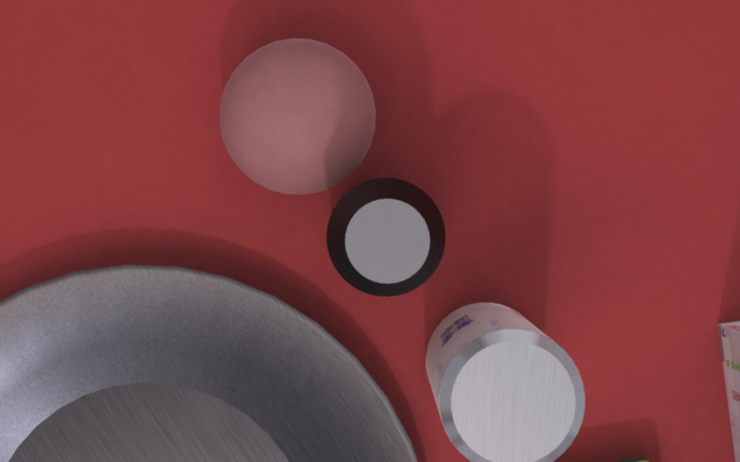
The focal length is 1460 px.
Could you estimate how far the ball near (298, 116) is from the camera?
0.59m.
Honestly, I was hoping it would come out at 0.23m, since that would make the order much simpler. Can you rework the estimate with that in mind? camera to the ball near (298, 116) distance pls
0.59m.
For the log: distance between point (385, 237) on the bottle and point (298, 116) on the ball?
0.096m.
